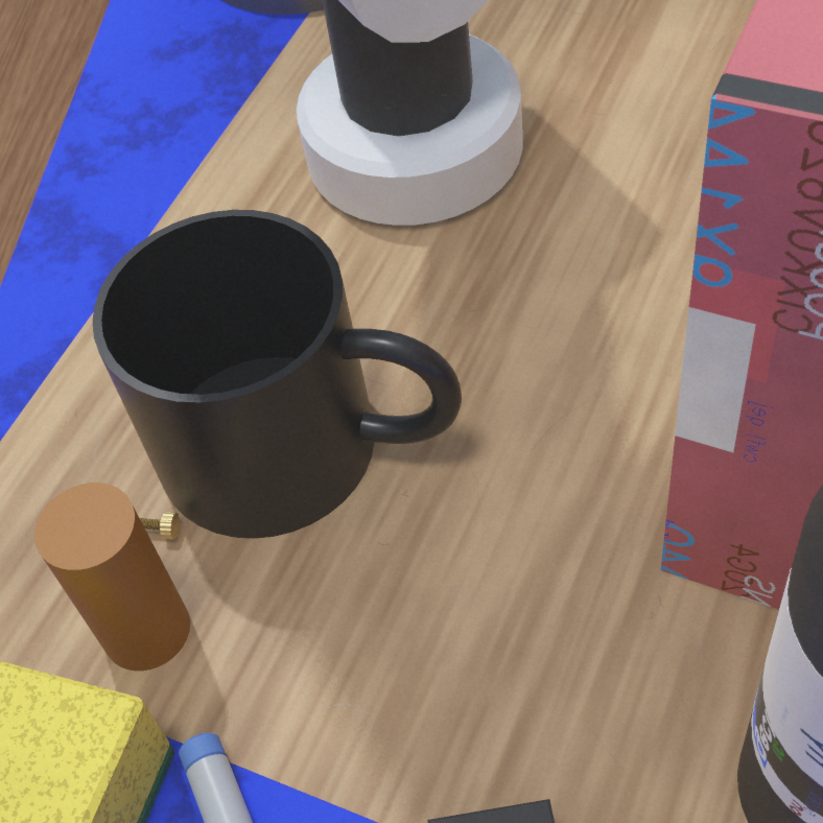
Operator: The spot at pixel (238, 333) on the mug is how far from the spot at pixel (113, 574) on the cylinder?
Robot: Around 132 mm, point to point.
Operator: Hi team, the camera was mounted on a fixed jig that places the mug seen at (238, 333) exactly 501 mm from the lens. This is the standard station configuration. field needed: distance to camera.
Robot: 501 mm, going by the figure you gave.
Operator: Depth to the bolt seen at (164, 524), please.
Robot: The camera is 467 mm from the bolt seen at (164, 524).
